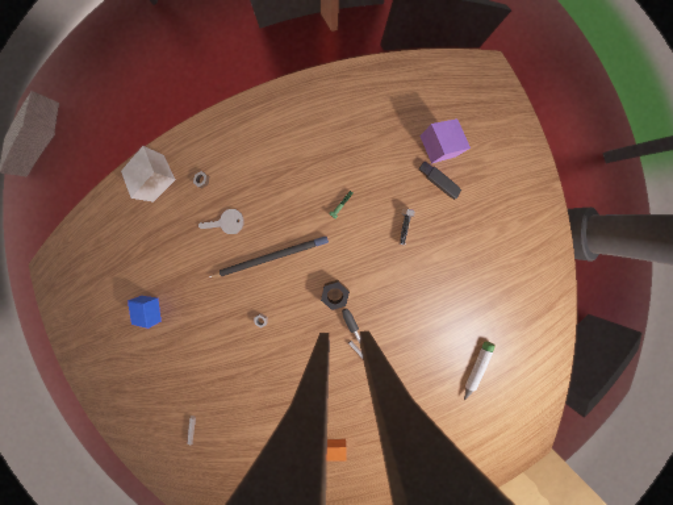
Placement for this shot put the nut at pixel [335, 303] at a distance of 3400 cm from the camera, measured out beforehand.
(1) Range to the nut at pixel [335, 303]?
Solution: I think there's been a mix-up: it looks like 24.1 cm, not 3400 cm.
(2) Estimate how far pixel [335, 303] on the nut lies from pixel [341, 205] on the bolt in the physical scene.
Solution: About 9.7 cm.
